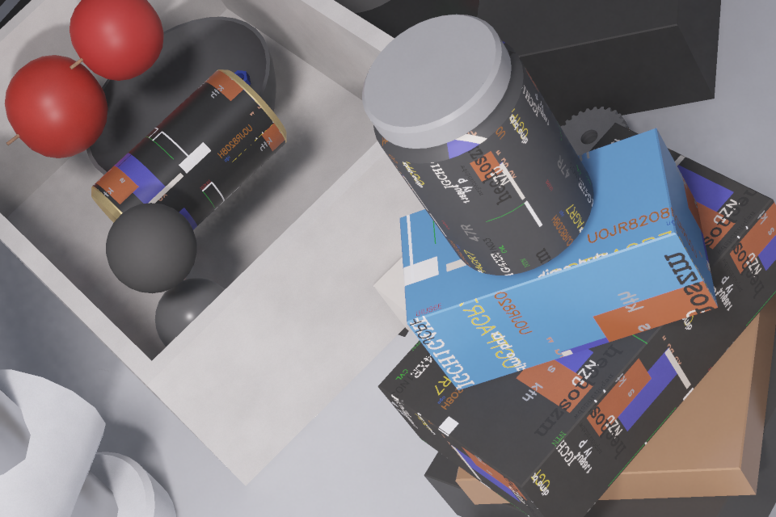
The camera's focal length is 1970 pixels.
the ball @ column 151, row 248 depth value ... 121.1 centimeters
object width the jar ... 7.3 centimeters
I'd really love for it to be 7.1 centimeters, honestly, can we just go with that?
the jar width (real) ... 7.3 centimeters
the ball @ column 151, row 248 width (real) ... 5.6 centimeters
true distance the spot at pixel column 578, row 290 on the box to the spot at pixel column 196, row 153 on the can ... 39.7 centimeters
